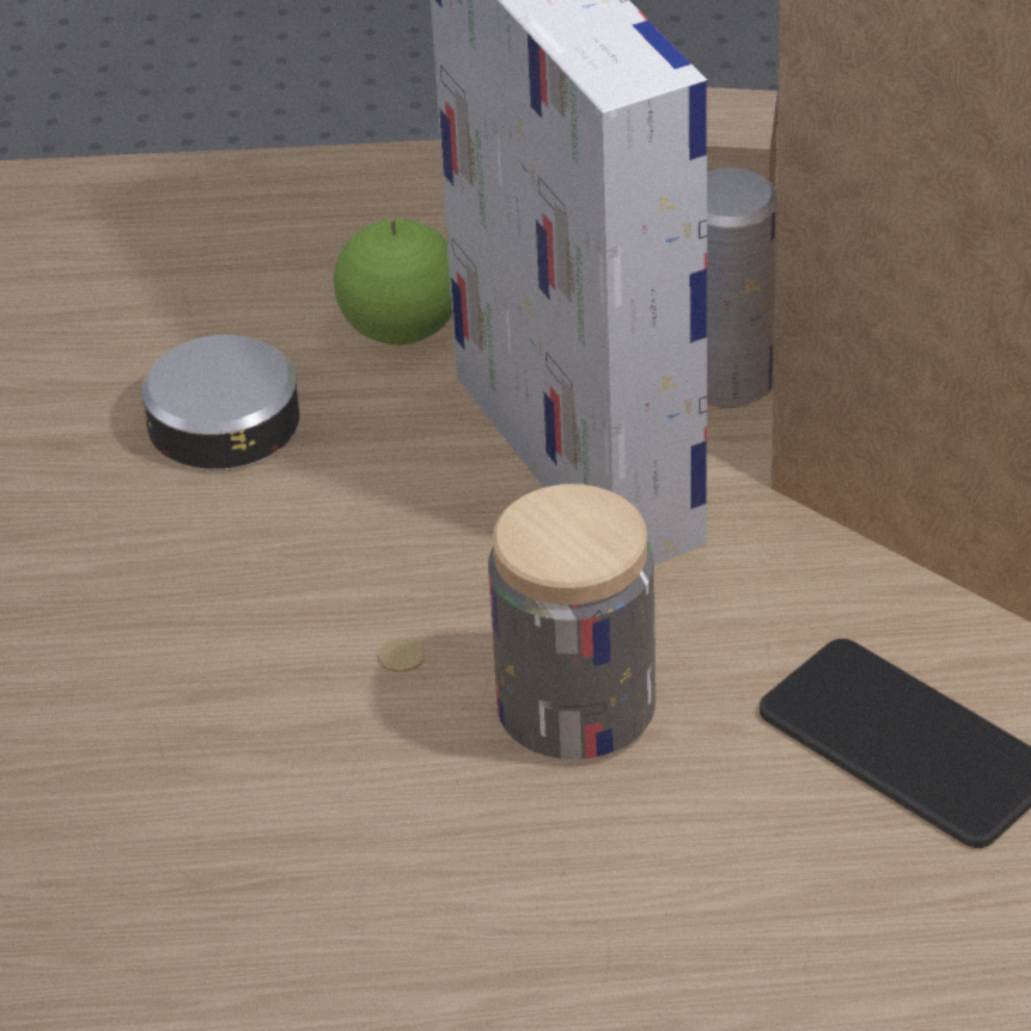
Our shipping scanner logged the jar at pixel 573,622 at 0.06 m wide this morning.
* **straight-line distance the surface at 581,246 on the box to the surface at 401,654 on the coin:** 0.18 m.
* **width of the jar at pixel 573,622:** 0.06 m.
